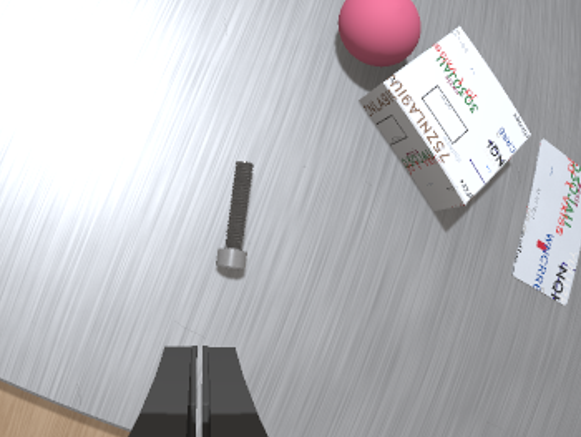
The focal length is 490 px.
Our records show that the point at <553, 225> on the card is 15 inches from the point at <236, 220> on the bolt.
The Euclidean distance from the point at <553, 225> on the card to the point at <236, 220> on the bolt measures 15 inches.
